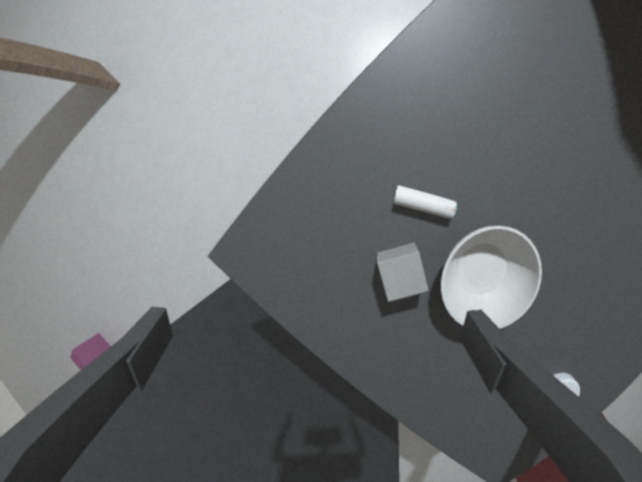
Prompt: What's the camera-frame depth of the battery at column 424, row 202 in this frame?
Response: 34.5cm.

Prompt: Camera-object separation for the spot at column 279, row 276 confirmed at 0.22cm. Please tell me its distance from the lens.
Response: It looks closer to 41.6cm, so I'd double-check that 0.22cm.

